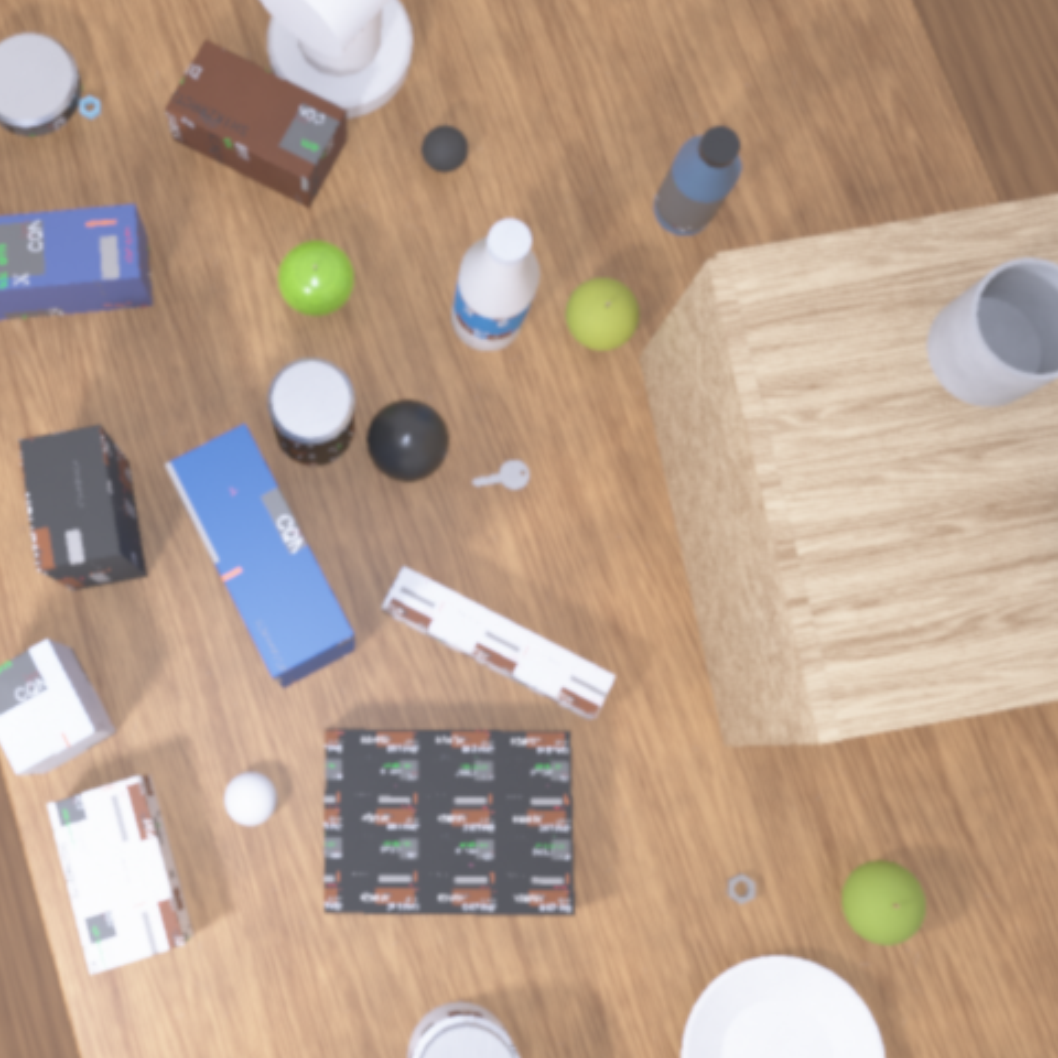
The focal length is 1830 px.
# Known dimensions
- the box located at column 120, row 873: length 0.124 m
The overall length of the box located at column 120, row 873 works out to 0.124 m.
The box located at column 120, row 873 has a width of 0.078 m.
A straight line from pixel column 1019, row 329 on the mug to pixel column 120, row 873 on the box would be 0.742 m long.
